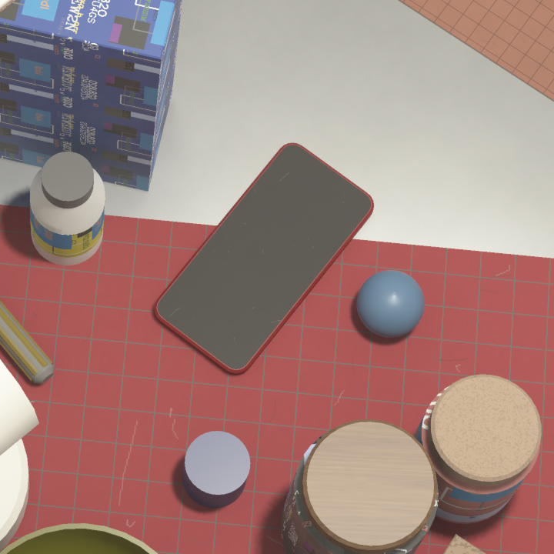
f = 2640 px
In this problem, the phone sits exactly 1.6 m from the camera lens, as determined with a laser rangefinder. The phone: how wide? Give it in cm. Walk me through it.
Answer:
Distance = 160.0 cm (your figure)
Edges: (219, 222), (308, 293)
Size in the image = √((308 - 219)² + (293 - 222)²) = 114 px
Physical size = distance × size in the image / focal length = 160.0 × 114 / 2640 = 6.9 cm
